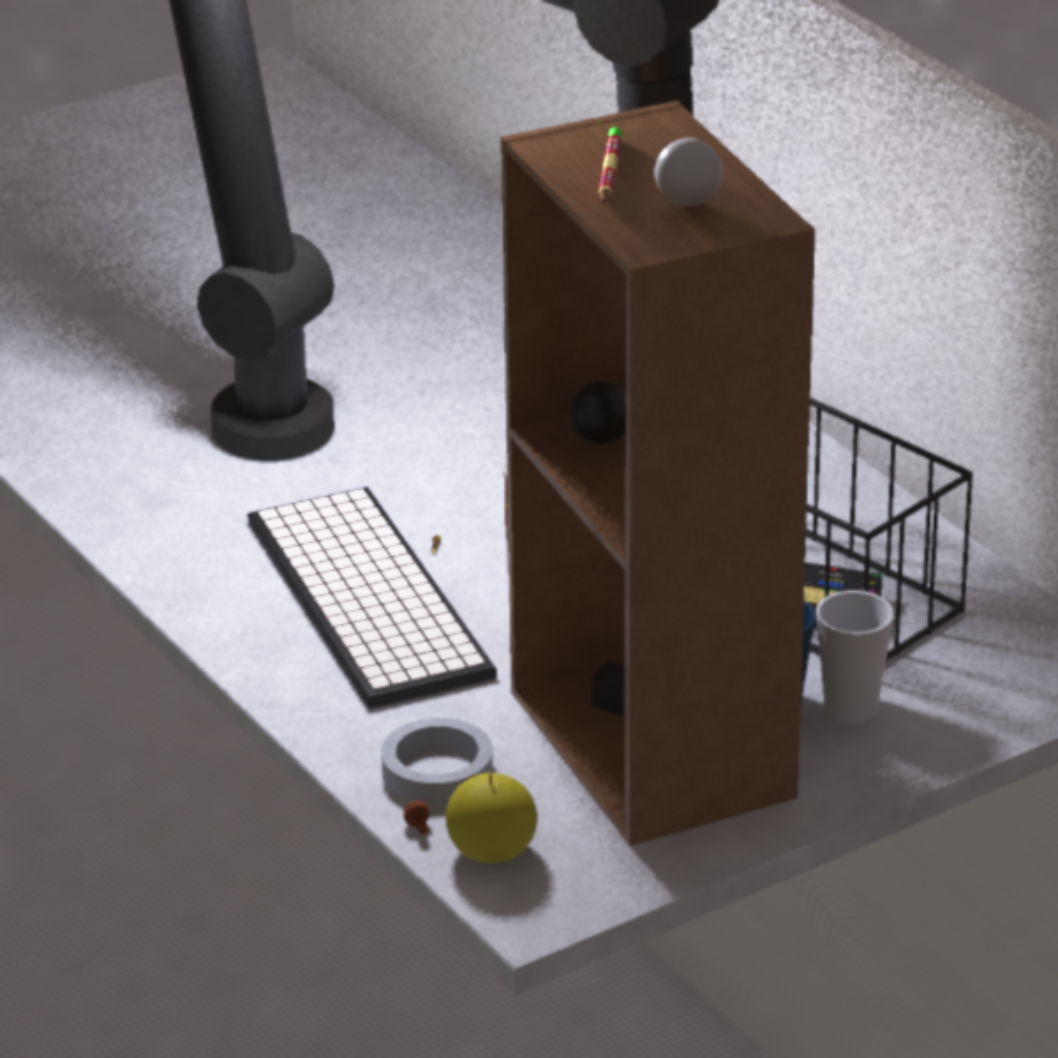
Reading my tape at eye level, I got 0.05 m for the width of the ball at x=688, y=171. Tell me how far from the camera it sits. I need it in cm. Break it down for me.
Real size = 5.0 cm (as stated)
Edges: (656, 172), (722, 172)
Size in pixels = 722 - 656 = 66 px
Focal length ≈ 3840 px
Distance = focal length * real size / size in pixels = 3840 * 5.0 / 66 = 290.9 cm
